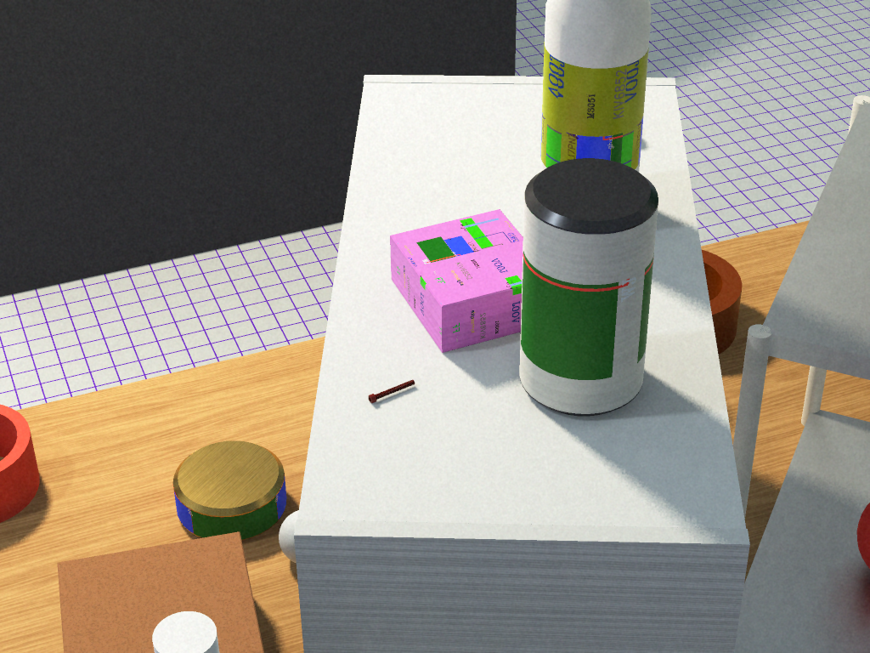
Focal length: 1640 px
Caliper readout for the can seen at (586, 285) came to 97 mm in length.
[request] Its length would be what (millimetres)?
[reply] 97
